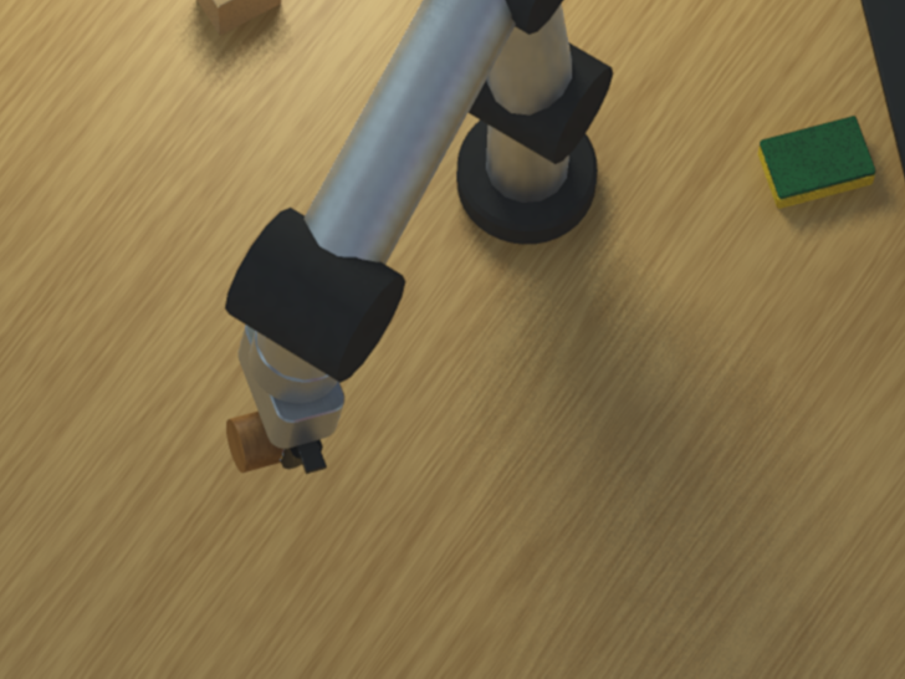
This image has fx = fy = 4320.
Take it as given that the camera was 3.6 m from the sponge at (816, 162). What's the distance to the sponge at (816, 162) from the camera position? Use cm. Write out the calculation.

Distance from the camera: about 360.0 cm, as given
There's nothing to calculate: the depth is 360.0 cm.
